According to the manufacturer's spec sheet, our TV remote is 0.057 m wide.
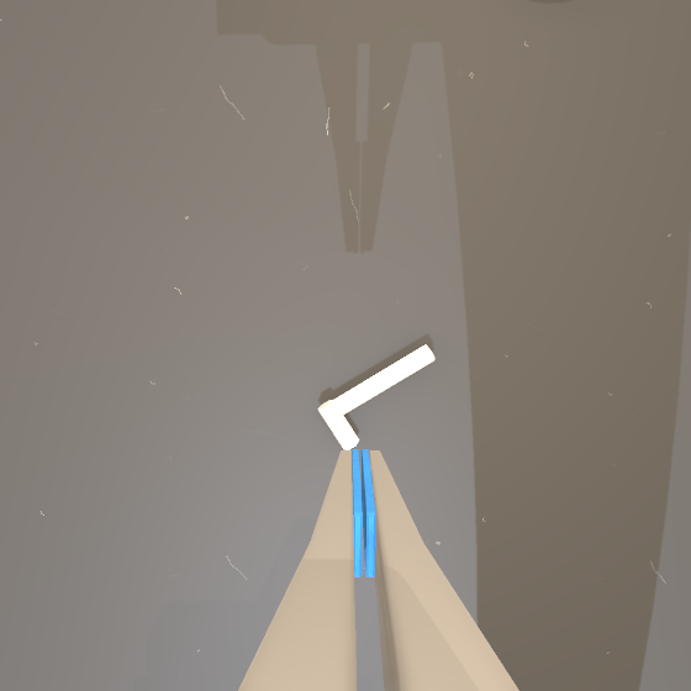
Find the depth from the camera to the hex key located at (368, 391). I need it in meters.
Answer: 0.199 m.
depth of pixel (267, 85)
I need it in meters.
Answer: 0.184 m.
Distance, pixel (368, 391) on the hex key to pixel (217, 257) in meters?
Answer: 0.097 m.
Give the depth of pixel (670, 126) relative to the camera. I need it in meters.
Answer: 0.191 m.
